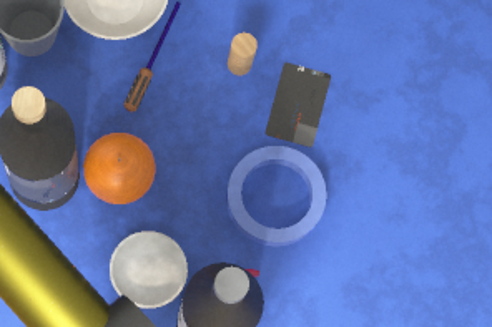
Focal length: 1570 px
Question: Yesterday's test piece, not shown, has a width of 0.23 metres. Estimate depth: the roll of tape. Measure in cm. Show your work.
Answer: True span ≈ 10.4 cm
Endpoints: (226, 195), (324, 195)
Span in pixels = 324 - 226 = 98 px
Depth = focal length × true span / span in pixels = 1570 × 10.4 / 98 = 166.6 cm
